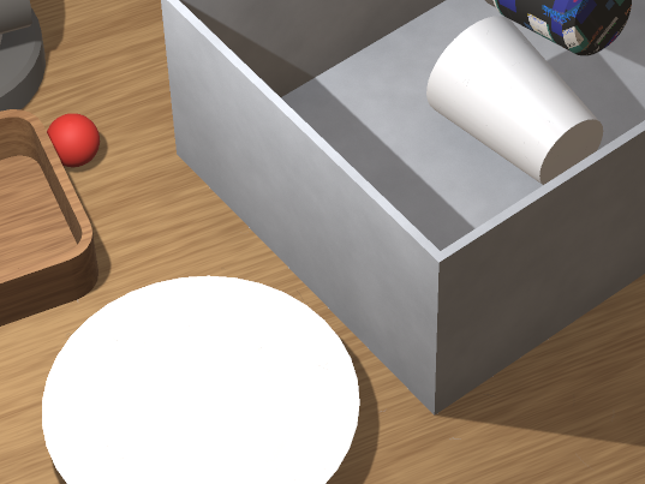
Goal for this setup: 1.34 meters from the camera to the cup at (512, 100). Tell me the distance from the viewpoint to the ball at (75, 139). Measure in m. 1.76 meters
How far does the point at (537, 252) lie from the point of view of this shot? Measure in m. 1.59 meters
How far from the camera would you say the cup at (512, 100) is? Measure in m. 1.72 meters
